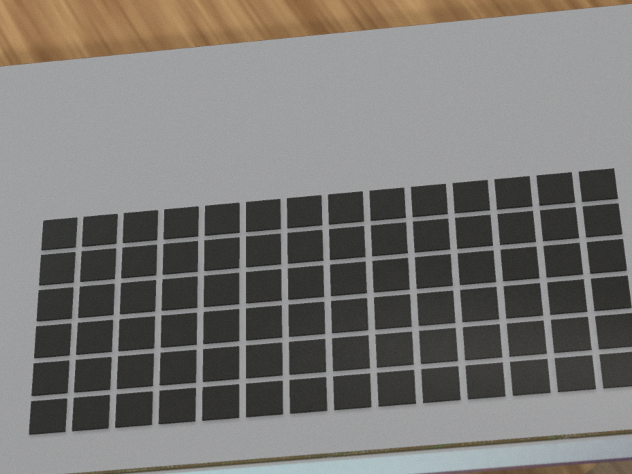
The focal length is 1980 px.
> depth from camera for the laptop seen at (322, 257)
Approx. 88.5 centimeters.
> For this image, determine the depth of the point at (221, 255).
Approx. 89.3 centimeters.
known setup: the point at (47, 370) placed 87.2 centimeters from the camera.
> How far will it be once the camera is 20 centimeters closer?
67.2 centimeters.
